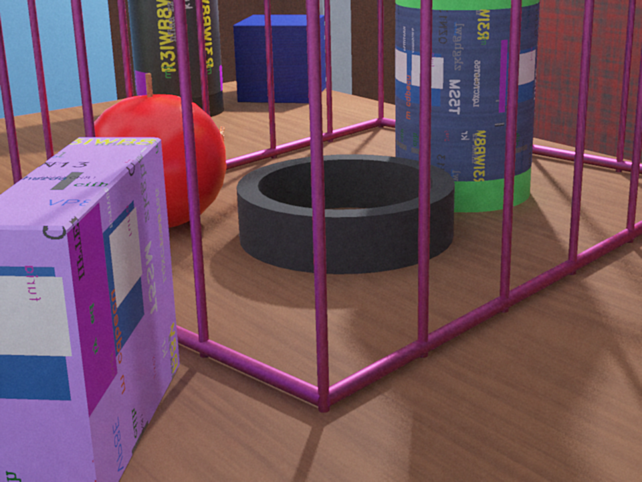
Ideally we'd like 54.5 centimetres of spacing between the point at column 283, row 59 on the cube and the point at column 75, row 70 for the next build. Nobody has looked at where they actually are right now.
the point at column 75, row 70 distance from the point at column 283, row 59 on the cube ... 42.1 centimetres
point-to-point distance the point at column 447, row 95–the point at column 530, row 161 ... 5.9 centimetres
